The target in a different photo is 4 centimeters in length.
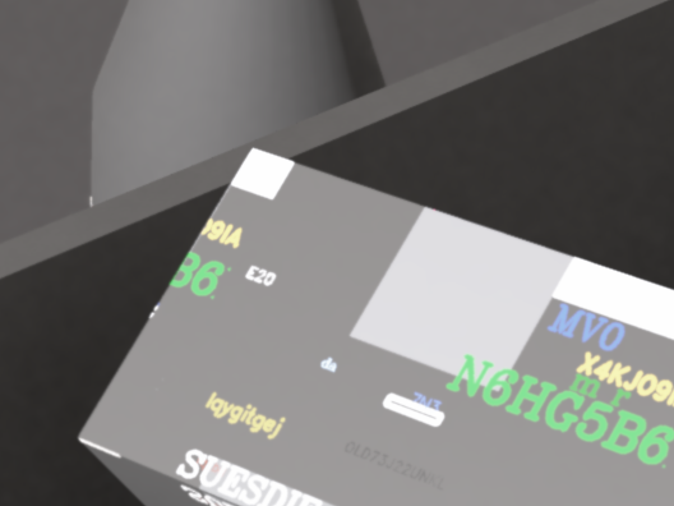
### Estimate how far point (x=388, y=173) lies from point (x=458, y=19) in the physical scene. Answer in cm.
333.5

